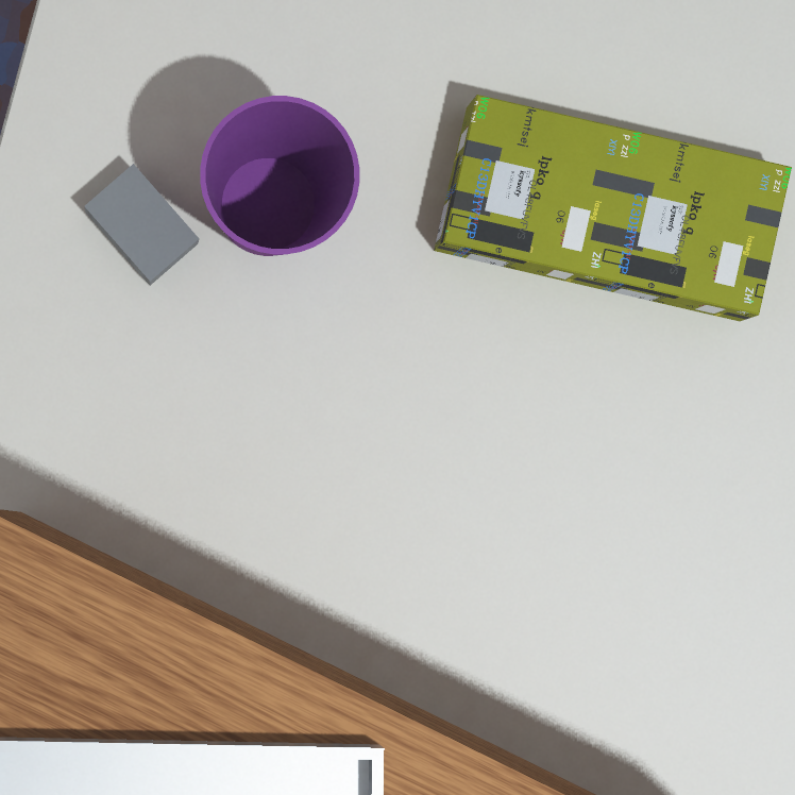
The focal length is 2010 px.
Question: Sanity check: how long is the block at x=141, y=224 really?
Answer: 59 millimetres.

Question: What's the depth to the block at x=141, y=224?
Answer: 1164 millimetres.

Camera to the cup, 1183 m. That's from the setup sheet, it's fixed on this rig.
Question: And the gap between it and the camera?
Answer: That 1183 m doesn't fit this picture. I'd estimate 1183 millimetres.

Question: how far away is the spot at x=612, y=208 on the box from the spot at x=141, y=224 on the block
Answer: 269 millimetres.

